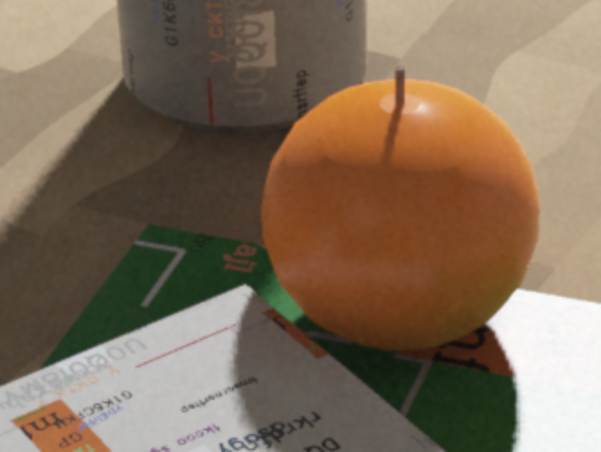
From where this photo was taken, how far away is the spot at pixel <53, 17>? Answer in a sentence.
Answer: Its depth is about 71 cm.
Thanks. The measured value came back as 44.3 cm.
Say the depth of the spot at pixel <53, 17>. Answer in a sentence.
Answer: No need to estimate: it's 44.3 cm.
